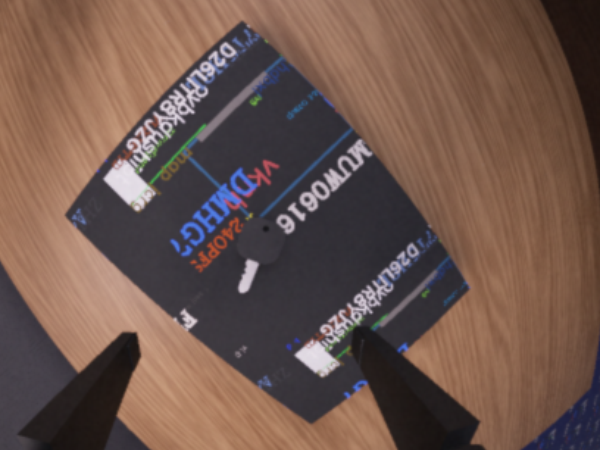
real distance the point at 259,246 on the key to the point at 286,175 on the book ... 1.8 inches.
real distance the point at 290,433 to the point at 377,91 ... 12 inches.
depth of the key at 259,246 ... 7.6 inches.
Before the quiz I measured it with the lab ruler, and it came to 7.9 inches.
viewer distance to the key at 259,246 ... 7.9 inches.
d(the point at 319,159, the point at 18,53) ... 10.4 inches.
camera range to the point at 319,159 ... 7.9 inches.
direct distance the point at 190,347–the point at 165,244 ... 4 inches.
